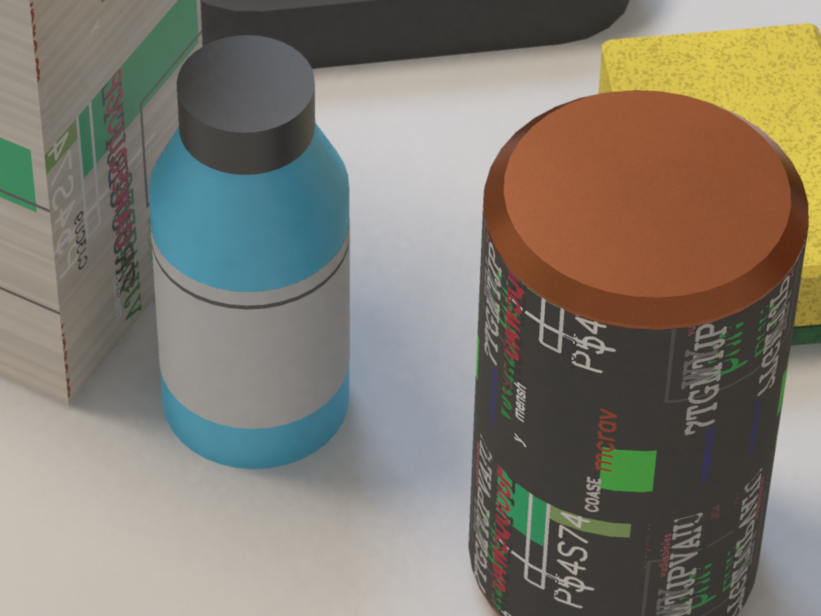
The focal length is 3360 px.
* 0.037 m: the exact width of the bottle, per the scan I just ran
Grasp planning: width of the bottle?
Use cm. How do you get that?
True span = 3.7 cm (as stated)
Answer: 3.7 cm
